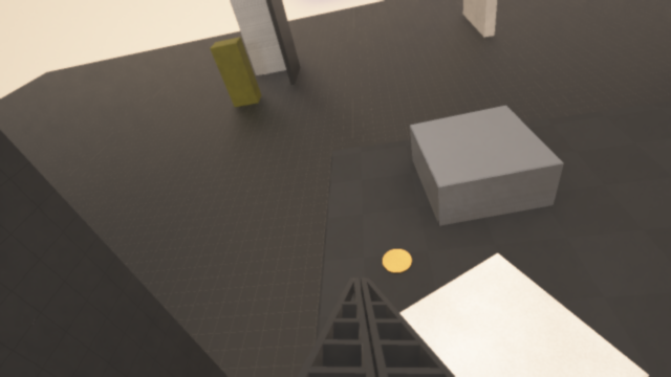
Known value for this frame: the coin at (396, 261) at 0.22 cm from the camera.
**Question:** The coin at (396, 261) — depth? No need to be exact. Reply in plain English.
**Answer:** About 24 cm, going by the photo. Is 0.22 cm a typo?

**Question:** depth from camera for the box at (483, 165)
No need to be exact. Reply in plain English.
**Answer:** Around 24 cm.

